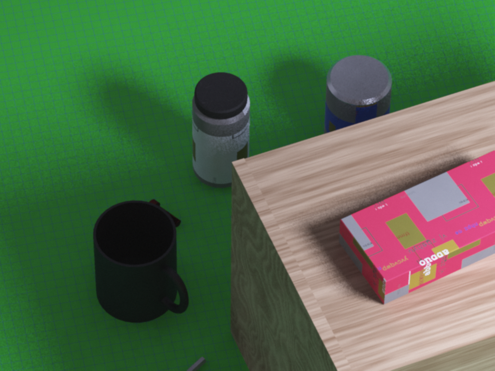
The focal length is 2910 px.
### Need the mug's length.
0.14 m

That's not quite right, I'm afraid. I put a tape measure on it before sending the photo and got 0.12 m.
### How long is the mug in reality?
0.12 m

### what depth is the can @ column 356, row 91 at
2.9 m

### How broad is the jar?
0.06 m

